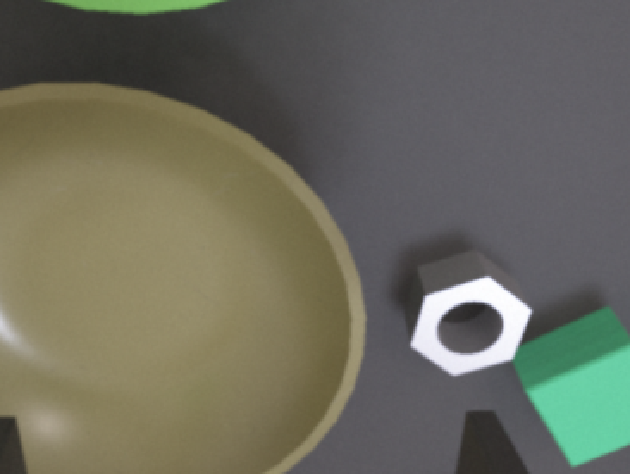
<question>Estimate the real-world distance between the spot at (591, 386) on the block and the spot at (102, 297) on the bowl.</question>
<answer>12 cm.</answer>
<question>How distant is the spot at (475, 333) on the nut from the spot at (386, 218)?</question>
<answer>4 cm.</answer>
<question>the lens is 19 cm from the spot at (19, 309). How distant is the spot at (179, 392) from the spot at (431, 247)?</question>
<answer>8 cm.</answer>
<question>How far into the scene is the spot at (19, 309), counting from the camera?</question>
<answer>19 cm.</answer>
